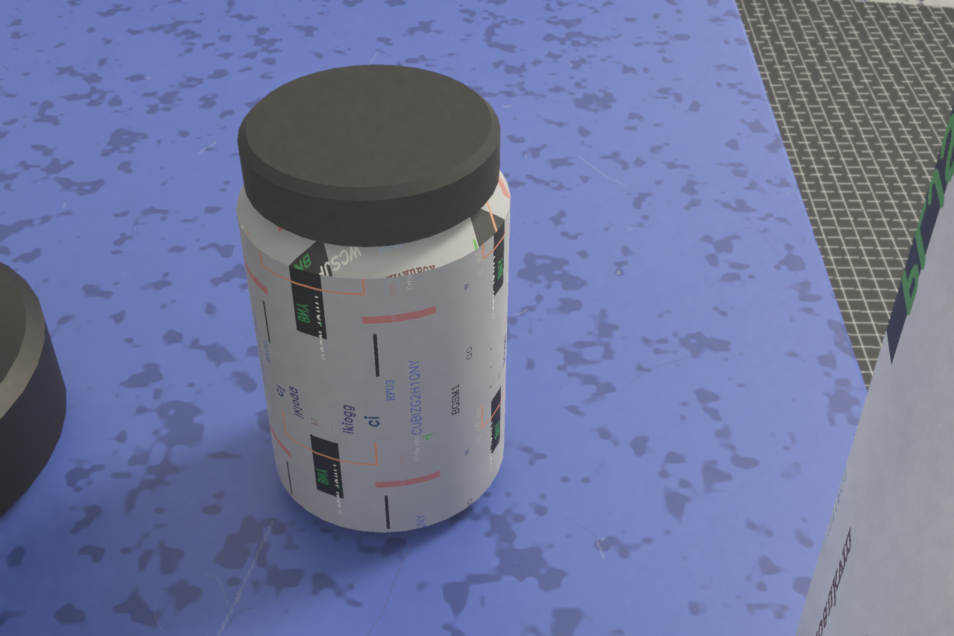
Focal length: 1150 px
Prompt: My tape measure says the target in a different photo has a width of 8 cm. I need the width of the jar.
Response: 6 cm

